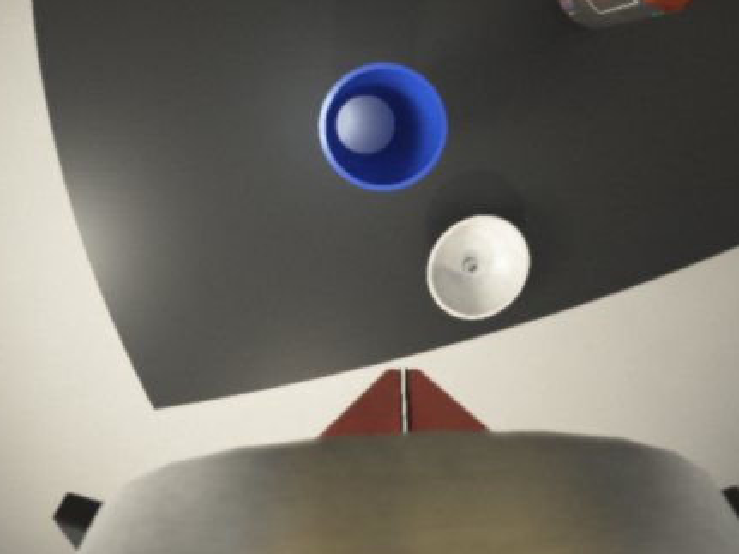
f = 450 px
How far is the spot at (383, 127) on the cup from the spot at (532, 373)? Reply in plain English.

Approximately 1345 millimetres.

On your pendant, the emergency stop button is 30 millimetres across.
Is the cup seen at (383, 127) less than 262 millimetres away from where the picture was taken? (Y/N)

N

